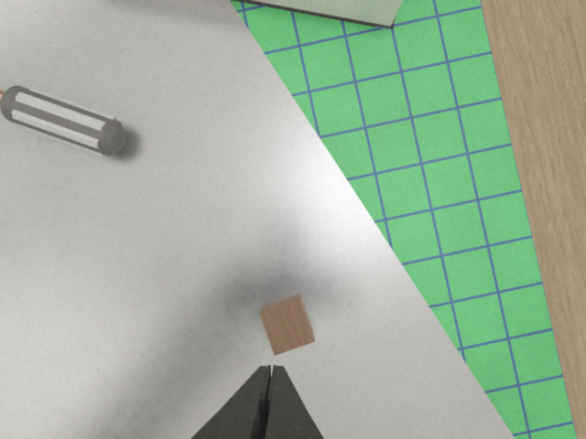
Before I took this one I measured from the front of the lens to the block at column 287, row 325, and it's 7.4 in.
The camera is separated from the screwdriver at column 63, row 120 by 7.2 in.
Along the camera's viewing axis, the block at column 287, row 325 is 7.4 in out.
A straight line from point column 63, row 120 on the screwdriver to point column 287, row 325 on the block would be 6.1 in long.
